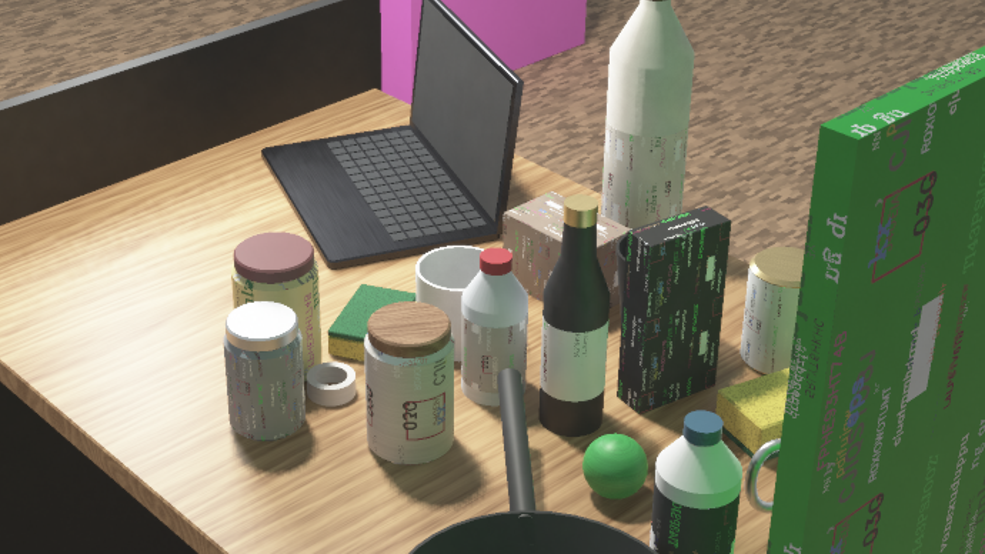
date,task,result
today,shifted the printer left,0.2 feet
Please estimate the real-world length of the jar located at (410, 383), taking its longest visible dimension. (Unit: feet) Roughly 0.5 feet.
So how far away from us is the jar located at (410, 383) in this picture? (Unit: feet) Roughly 4.6 feet.
